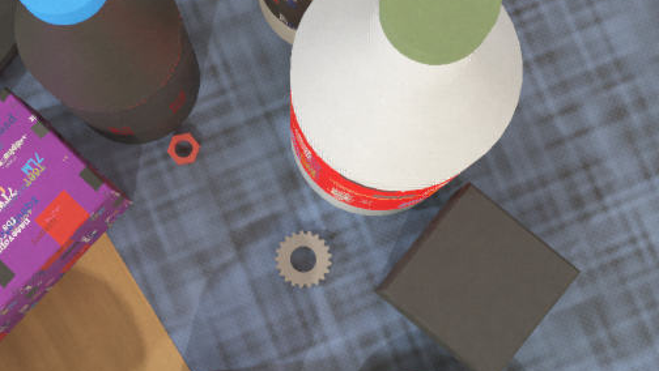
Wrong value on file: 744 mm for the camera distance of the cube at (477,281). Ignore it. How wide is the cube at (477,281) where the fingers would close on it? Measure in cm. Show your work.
Depth: about 60.2 cm
Endpoints: (420, 235), (535, 328)
Size in pixels = sqrt((535 - 420)^2 + (328 - 235)^2) = 148 px
Focal length: about 1480 px
Actual size = depth * size in pixels / focal length = 60.2 * 148 / 1480 = 6.0 cm
